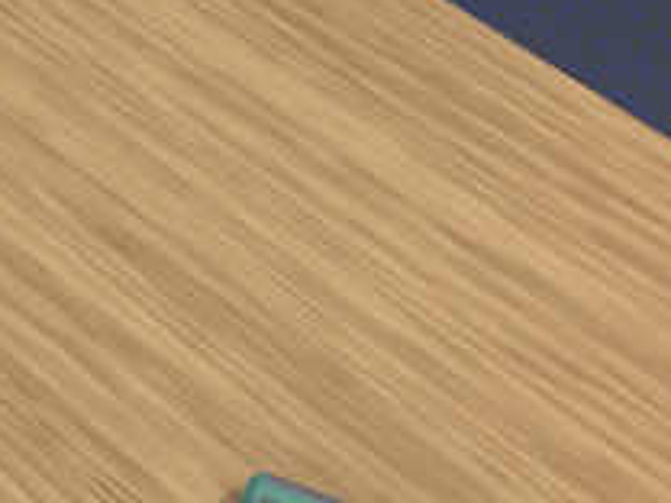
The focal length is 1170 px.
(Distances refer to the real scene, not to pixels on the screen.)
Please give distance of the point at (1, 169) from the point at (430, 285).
14.2 cm.
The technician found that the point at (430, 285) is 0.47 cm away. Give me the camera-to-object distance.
Roughly 37.9 cm. The 0.47 cm figure must have the wrong number or unit.
